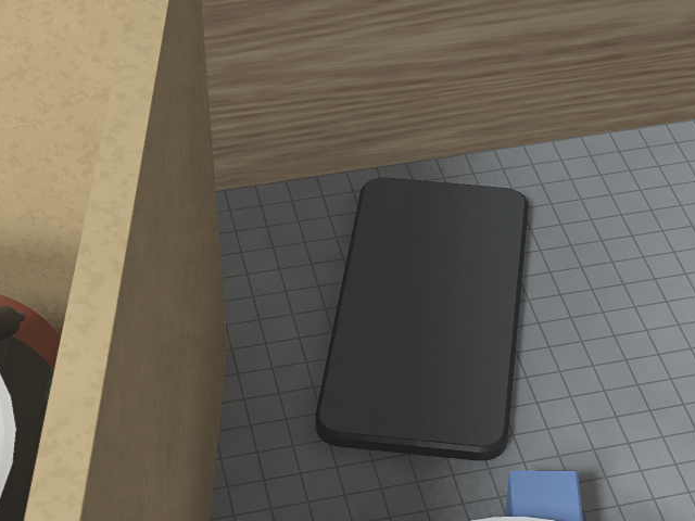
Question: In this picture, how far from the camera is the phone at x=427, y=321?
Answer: around 68.8 cm

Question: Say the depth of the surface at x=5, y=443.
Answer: around 46 cm

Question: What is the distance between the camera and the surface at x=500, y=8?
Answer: around 200.8 cm

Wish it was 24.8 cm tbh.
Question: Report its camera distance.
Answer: around 200.8 cm

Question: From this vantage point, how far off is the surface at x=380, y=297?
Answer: around 69.8 cm

